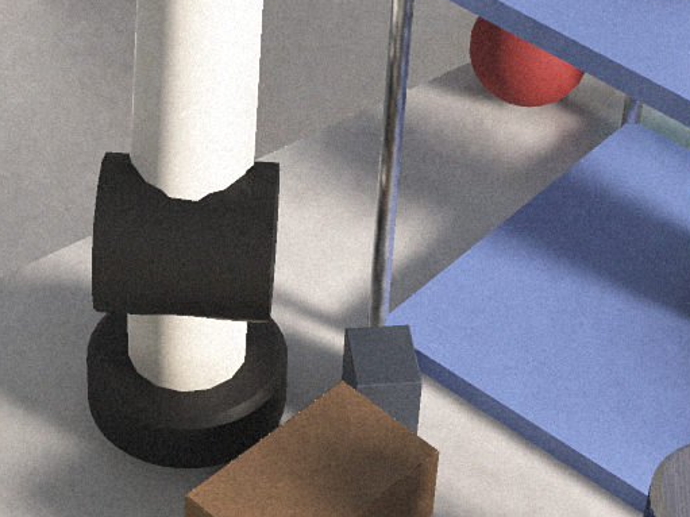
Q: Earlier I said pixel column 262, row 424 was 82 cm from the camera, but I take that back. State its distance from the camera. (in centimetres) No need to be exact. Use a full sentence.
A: The z-distance from the camera to pixel column 262, row 424 is 107 cm.
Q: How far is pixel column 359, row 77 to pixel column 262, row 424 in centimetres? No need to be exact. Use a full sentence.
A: In the real scene, pixel column 359, row 77 and pixel column 262, row 424 are separated by 142 cm, point to point.
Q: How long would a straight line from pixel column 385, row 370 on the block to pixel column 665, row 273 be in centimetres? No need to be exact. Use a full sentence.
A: The straight-line distance between pixel column 385, row 370 on the block and pixel column 665, row 273 is 17 cm.
